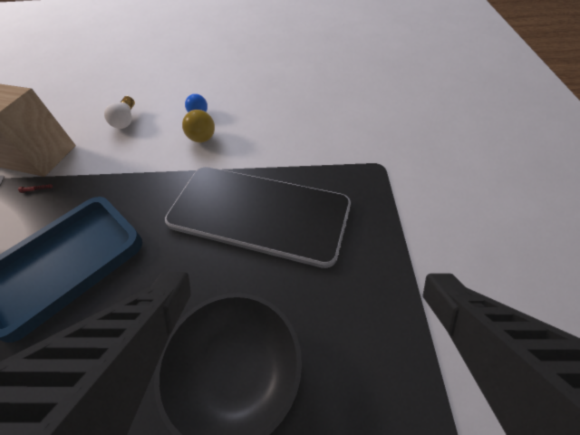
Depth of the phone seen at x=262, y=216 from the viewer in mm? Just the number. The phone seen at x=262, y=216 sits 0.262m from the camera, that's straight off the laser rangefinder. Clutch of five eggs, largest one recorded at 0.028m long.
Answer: 262
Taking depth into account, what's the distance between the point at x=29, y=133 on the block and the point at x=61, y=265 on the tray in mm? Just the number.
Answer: 138
